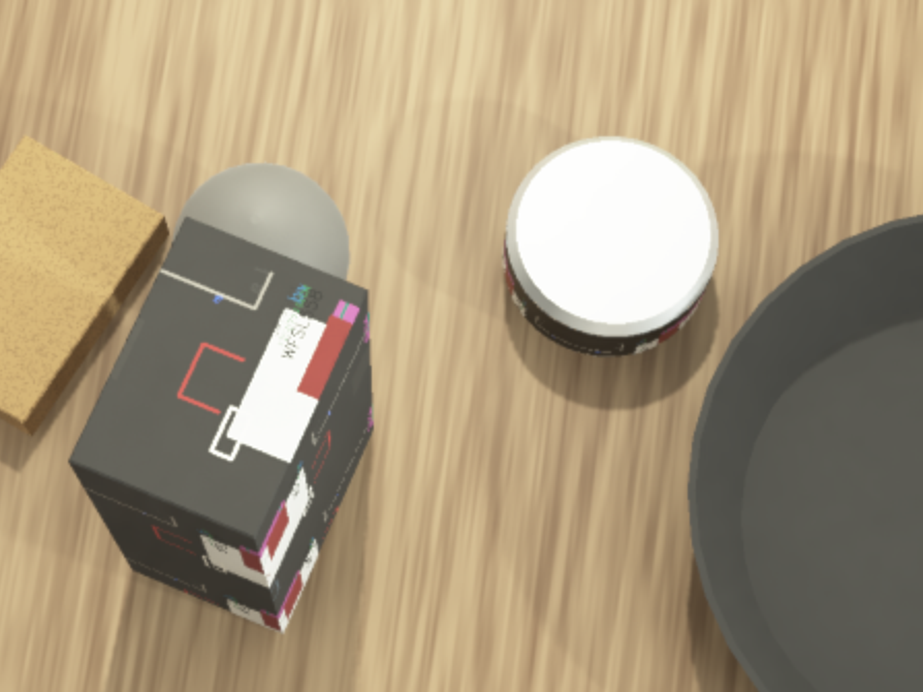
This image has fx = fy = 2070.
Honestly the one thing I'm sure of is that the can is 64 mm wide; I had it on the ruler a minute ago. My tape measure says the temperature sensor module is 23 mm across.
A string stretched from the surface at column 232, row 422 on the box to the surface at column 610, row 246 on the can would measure 168 mm.
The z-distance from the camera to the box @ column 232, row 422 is 505 mm.
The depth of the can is 624 mm.
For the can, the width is 64 mm.
